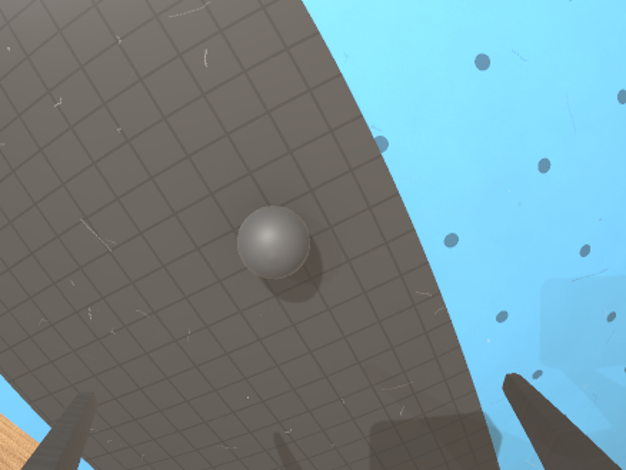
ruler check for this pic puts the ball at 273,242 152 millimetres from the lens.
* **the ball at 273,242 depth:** 152 millimetres
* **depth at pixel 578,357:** 220 millimetres
